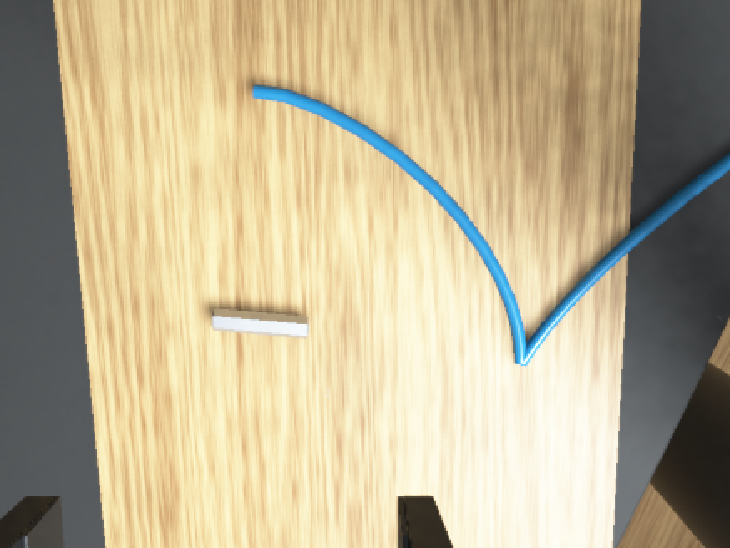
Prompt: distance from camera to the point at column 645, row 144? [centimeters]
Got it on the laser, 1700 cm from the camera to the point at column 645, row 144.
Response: That 1700 cm doesn't fit this picture. I'd estimate 31.9 cm.

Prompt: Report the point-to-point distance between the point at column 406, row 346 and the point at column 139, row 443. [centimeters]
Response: 12.8 cm

